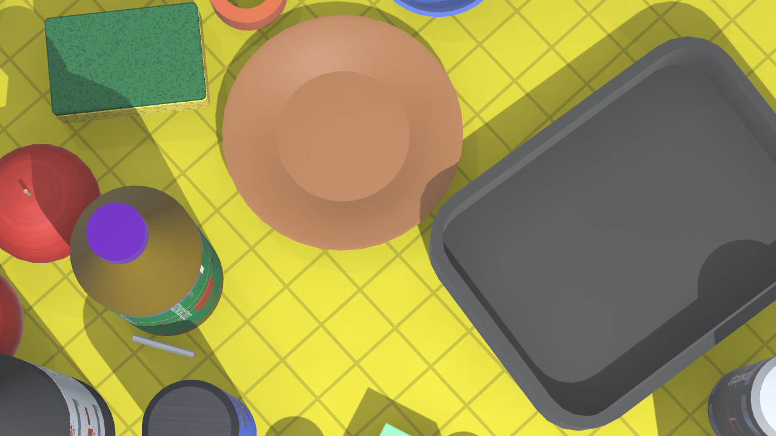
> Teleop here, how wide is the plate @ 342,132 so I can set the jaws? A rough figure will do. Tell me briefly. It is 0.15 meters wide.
From what you told me, 0.15 meters.
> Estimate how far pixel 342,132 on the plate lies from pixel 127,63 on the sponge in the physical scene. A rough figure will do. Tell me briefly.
It comes to 0.14 meters.
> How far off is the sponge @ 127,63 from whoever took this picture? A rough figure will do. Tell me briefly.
The depth is 1.05 meters.
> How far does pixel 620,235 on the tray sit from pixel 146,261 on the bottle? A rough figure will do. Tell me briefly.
Straight line: 0.33 meters.
